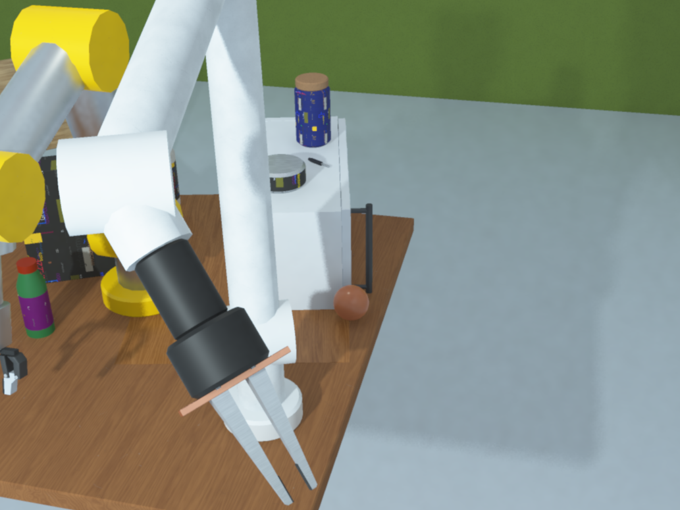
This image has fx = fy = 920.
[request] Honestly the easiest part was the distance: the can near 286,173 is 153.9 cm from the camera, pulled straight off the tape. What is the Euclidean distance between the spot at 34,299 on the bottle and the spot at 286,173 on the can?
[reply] about 46.1 cm
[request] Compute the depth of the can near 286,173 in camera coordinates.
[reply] 153.9 cm
